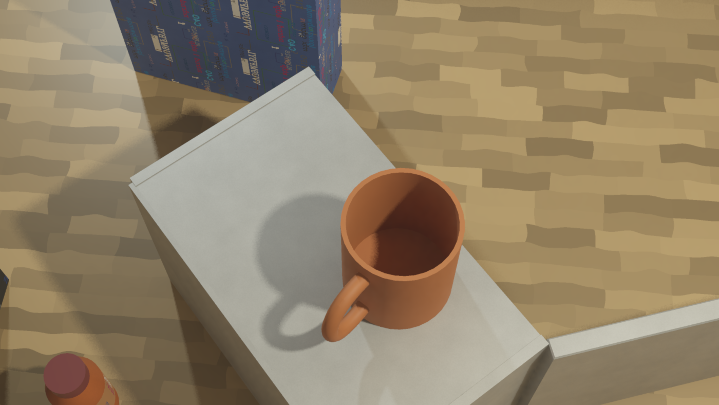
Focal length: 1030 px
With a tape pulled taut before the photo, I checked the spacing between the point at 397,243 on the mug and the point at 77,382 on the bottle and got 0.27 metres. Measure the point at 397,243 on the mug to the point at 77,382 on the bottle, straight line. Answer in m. 0.27 metres
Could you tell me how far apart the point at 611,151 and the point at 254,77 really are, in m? approximately 0.343 metres
